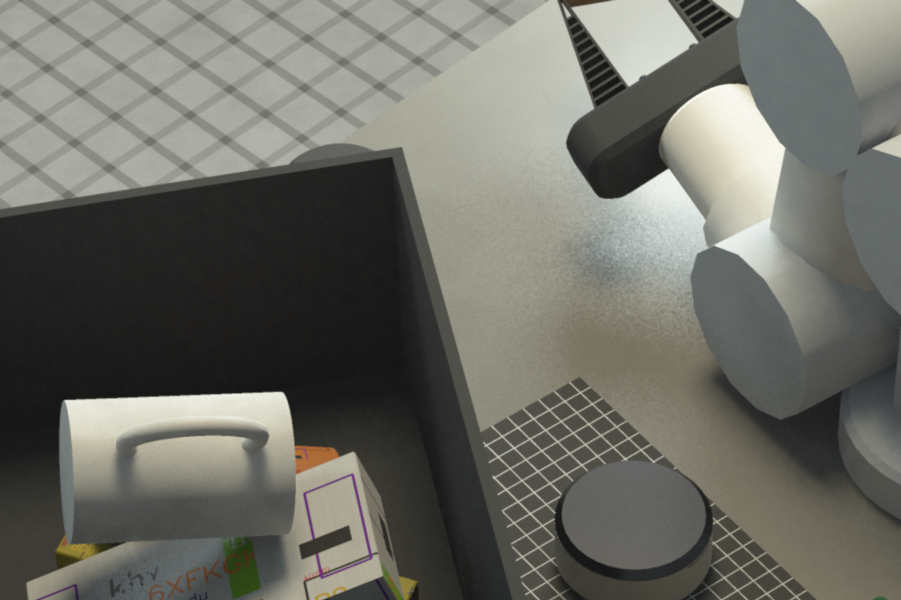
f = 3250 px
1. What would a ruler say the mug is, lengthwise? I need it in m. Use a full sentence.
The span of the mug along its longest direction is 0.12 m.
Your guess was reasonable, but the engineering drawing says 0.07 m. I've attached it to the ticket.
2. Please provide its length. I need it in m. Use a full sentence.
The true length of the mug, not its pixel size, is 0.07 m.
